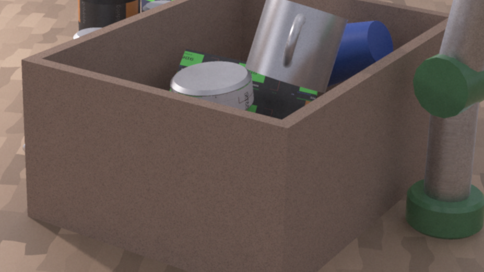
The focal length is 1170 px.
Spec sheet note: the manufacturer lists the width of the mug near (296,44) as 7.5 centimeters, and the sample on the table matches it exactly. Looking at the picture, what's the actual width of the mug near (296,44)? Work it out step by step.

Physical size ≈ 7.5 cm (as stated)
Answer: 7.5 cm
